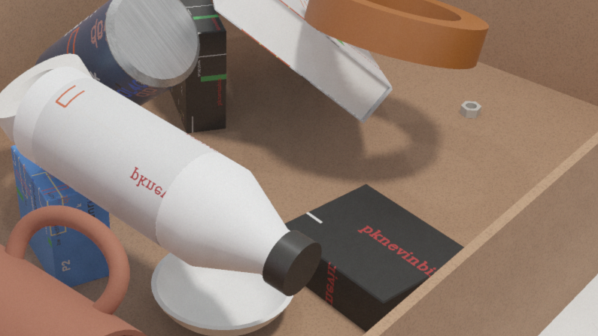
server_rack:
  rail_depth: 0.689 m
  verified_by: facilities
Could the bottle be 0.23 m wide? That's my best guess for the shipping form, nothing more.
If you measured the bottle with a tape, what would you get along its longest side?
Roughly 0.182 m.
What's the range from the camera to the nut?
Roughly 0.803 m.
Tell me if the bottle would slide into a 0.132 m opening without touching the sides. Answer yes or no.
Yes.
